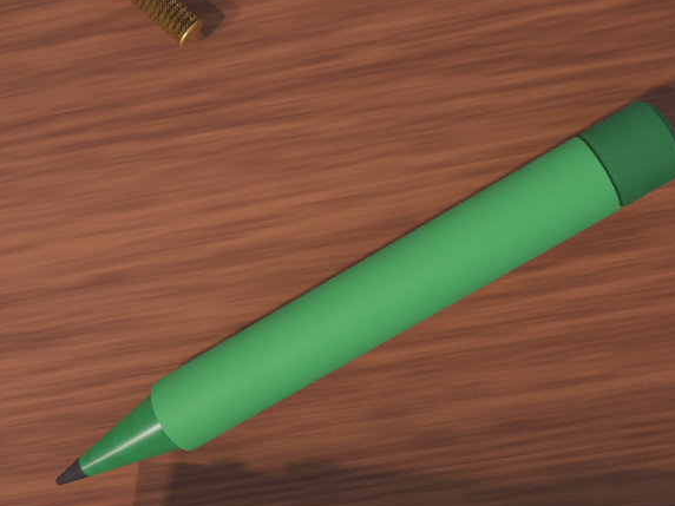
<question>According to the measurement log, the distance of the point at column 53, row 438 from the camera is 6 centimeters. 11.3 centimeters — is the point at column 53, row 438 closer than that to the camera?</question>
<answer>Yes.</answer>
